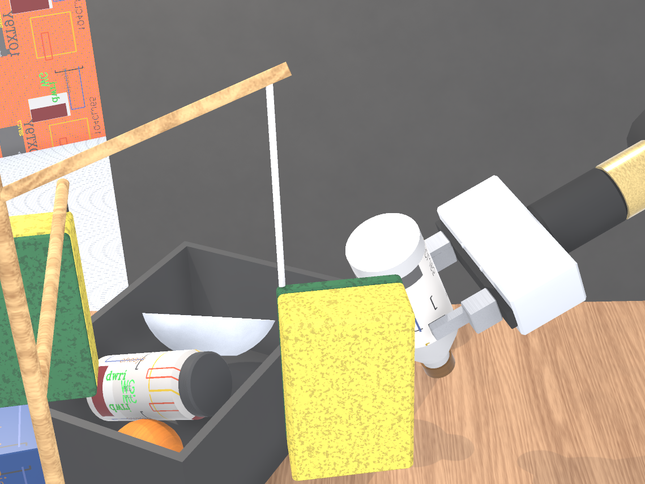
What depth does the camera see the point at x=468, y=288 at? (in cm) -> 152.6 cm.
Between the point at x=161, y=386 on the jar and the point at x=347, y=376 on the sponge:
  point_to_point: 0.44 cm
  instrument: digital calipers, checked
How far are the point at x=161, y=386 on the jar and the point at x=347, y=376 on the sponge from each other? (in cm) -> That 0.44 cm doesn't fit this picture. I'd estimate 51.4 cm.
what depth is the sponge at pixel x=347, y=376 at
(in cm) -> 43.9 cm.
